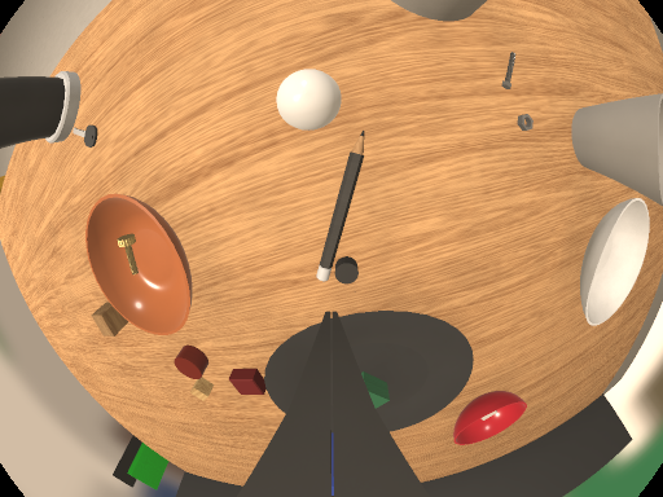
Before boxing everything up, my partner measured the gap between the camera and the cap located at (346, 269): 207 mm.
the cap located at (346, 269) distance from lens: 207 mm
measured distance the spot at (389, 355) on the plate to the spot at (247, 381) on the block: 175 mm
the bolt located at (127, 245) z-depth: 196 mm
